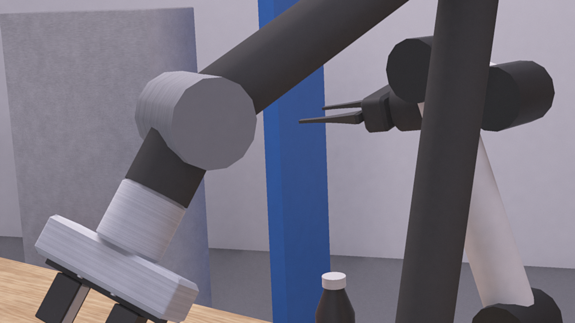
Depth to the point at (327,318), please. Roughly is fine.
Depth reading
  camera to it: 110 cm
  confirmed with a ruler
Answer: 110 cm
